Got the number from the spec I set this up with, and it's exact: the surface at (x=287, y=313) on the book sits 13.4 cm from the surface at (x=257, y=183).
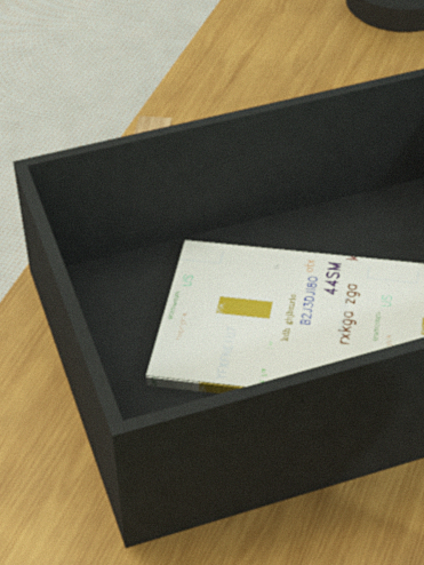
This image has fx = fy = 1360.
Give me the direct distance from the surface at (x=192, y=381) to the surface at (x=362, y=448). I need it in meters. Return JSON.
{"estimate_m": 0.15}
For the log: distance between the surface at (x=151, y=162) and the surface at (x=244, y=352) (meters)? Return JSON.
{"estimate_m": 0.177}
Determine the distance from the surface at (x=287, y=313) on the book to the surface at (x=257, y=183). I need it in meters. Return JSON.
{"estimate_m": 0.134}
